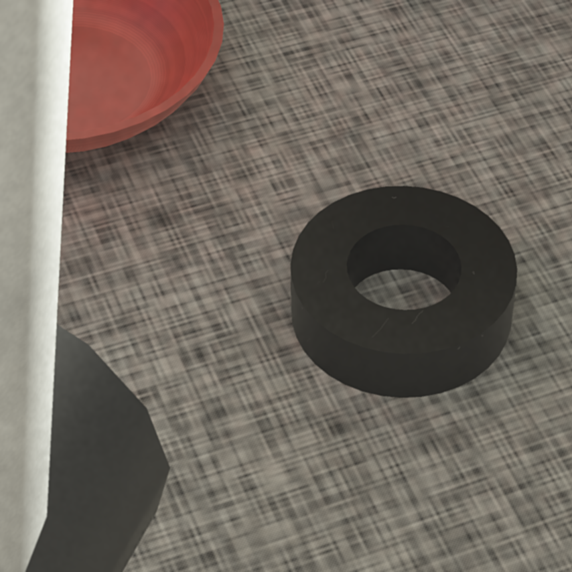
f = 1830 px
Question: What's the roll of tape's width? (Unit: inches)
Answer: 2.4 inches

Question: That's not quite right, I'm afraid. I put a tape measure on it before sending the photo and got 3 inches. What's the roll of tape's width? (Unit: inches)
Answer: 3 inches

